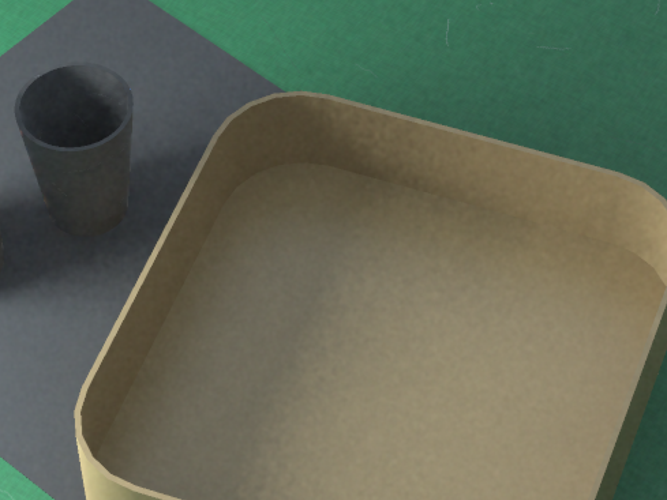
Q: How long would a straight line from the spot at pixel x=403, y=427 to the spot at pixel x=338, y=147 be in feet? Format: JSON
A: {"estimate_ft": 0.7}
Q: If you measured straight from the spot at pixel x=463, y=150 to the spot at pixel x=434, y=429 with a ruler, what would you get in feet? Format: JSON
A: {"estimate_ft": 0.6}
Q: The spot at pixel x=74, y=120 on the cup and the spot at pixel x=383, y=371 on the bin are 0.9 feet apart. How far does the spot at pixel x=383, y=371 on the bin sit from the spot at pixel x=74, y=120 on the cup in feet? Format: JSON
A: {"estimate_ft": 0.9}
